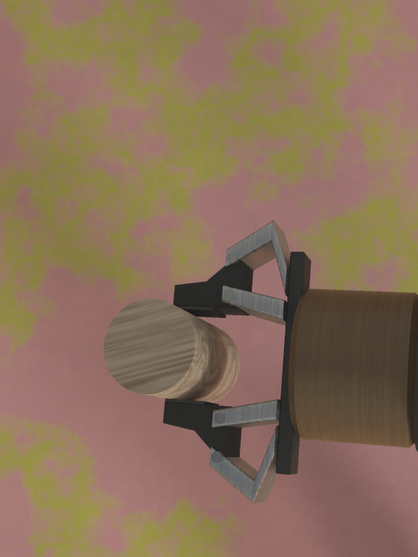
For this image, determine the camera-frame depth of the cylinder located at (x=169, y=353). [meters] 0.369 meters
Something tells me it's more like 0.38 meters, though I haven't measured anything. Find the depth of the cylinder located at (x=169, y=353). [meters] 0.369 meters
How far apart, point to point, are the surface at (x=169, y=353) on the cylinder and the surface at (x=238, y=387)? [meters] 0.3 meters
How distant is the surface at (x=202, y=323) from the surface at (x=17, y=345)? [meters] 0.301 meters
